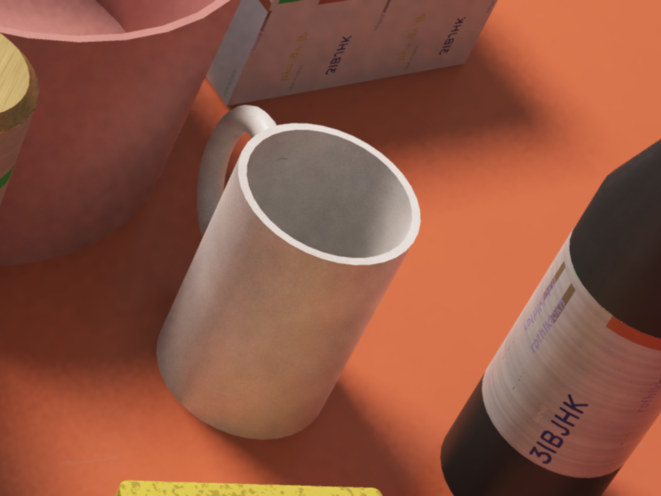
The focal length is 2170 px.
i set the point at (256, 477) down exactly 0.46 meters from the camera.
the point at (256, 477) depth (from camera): 0.46 meters.
